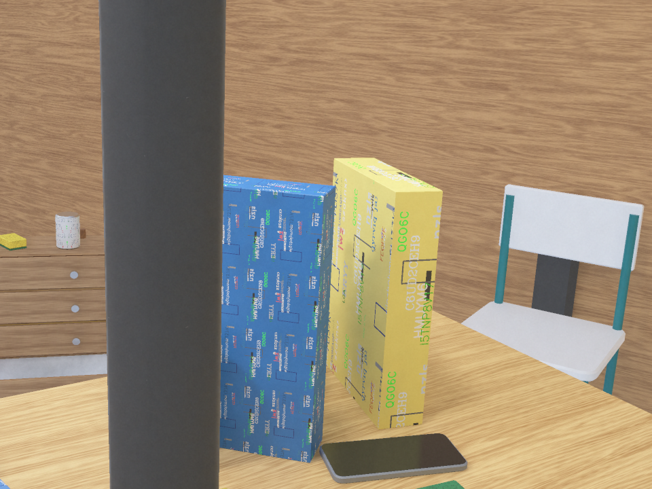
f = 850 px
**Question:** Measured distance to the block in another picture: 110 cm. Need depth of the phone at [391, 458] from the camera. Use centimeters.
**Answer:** around 89.7 cm

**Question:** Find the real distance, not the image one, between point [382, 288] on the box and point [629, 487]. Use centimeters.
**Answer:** around 33 cm

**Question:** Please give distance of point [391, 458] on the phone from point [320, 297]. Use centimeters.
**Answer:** around 19.2 cm

